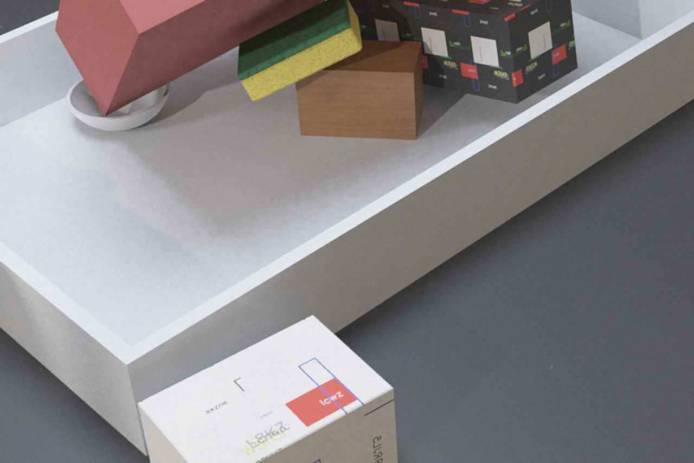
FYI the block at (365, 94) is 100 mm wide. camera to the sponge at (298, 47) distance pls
~1006 mm
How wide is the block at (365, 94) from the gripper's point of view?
100 mm
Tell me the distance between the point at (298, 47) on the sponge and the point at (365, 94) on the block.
~72 mm
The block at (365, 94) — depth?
~1047 mm
